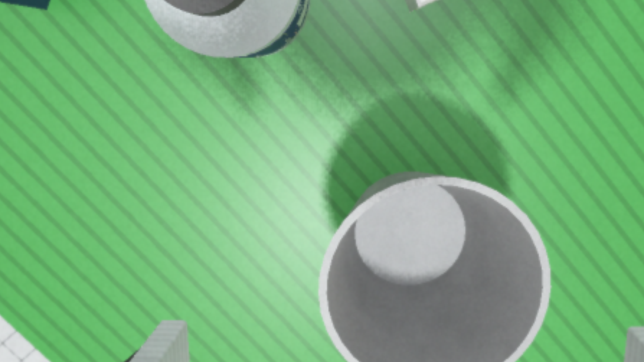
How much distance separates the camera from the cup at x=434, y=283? Close to 29 cm.
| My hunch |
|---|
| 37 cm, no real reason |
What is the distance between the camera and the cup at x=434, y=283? 29 cm, roughly.
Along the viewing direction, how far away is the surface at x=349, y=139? 28 cm from the camera.
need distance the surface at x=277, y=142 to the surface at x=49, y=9 My estimate is 12 cm.
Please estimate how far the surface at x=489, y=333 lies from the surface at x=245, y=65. About 16 cm apart.
